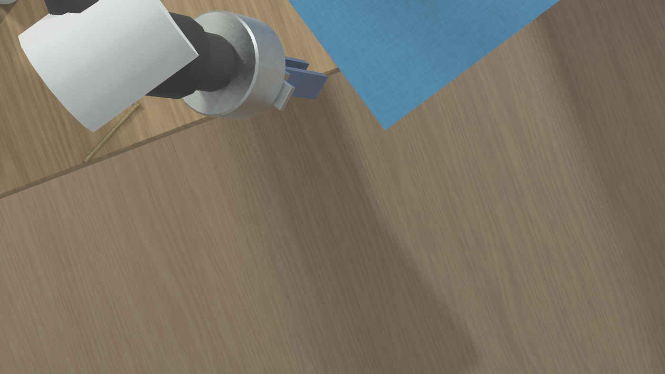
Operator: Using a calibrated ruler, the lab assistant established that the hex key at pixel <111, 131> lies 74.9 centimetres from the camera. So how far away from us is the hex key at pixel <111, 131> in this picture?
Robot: 74.9 centimetres
